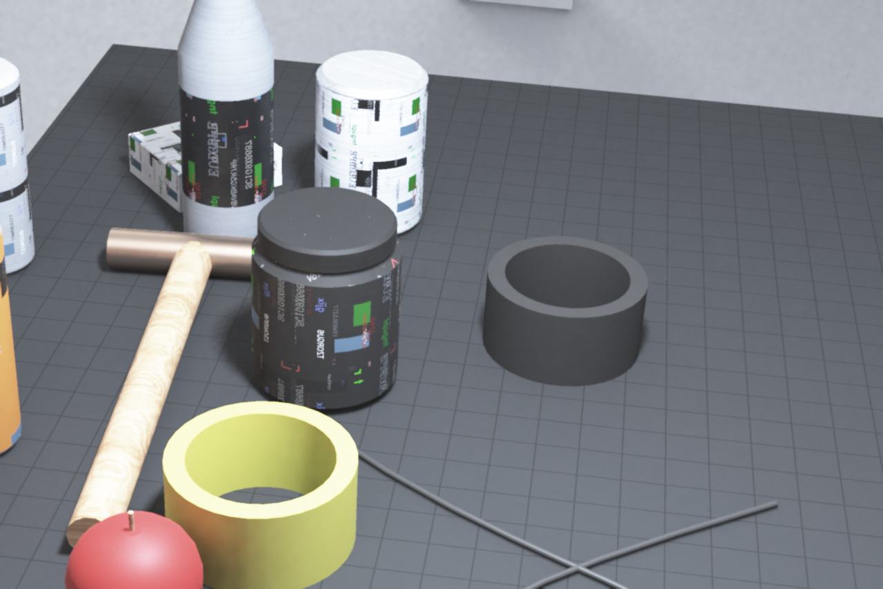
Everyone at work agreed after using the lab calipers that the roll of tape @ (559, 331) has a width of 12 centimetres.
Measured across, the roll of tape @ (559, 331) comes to 12 centimetres.
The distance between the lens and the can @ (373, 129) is 135.9 centimetres.
